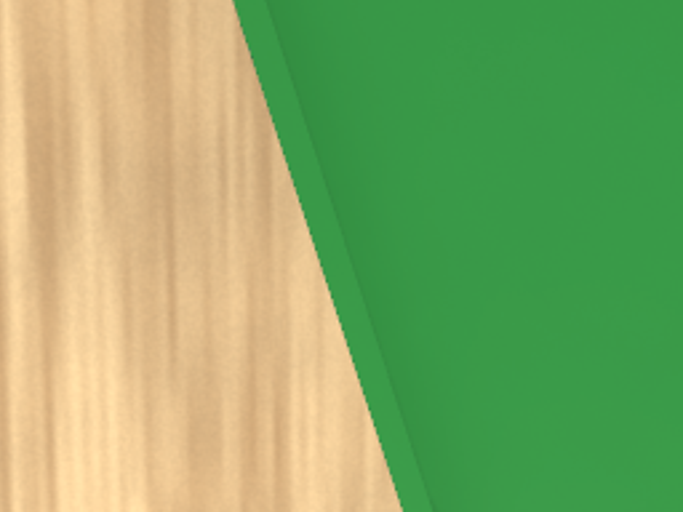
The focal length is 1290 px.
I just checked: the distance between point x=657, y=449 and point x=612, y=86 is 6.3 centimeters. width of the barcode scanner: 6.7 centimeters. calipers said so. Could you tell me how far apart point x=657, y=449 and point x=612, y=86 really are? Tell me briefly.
Straight line: 6.3 centimeters.

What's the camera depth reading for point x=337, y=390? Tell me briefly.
21.7 centimeters from the camera.

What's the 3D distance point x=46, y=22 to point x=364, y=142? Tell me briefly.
It comes to 5.1 centimeters.

